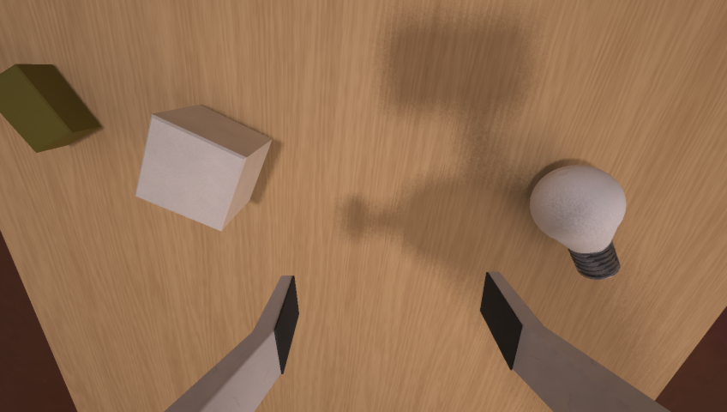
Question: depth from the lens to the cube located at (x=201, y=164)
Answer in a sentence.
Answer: The depth is 16.4 cm.

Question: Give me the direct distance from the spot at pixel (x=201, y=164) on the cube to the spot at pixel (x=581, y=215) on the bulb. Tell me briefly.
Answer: ~21.5 cm

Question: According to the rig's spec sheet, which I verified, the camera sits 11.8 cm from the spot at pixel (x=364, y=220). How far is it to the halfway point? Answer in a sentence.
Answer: Going by the figure you gave, it's 5.9 cm.

